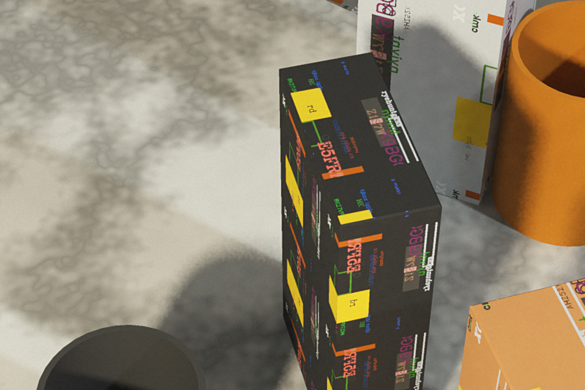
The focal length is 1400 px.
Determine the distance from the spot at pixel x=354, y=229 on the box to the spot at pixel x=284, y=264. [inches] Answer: 5.7 in
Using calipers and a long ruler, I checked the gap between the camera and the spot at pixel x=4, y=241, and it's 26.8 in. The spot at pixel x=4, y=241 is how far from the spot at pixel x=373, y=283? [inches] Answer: 9.5 in
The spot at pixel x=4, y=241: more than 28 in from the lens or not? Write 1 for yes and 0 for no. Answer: 0
